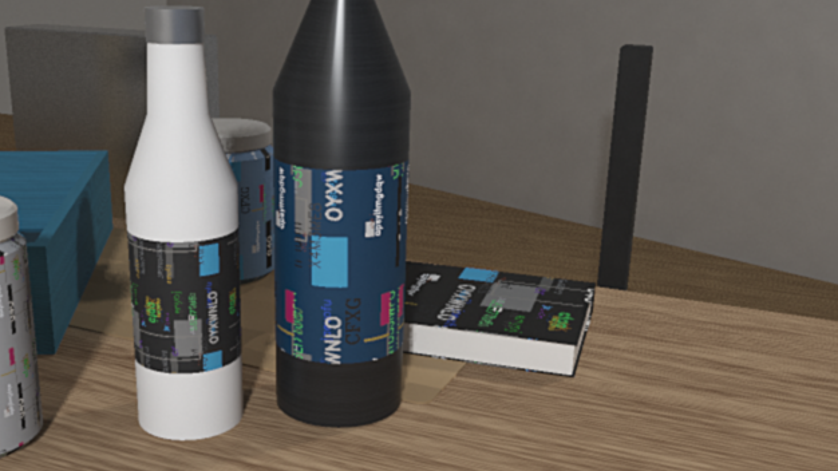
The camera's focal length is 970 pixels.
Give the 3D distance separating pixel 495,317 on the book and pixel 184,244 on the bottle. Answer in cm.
24.3 cm

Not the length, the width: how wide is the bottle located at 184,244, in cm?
5.7 cm

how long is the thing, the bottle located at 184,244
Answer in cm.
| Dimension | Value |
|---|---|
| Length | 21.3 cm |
21.3 cm

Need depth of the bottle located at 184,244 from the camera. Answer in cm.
45.8 cm

